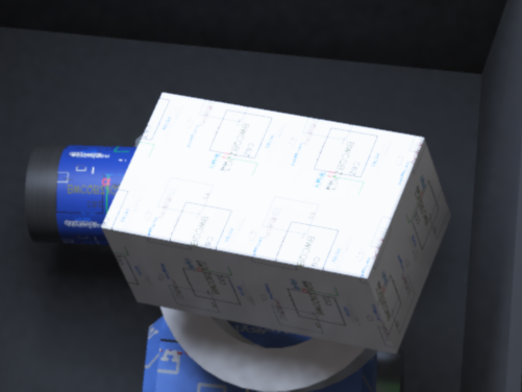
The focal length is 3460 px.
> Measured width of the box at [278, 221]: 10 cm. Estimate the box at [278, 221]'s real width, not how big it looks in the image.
10 cm.
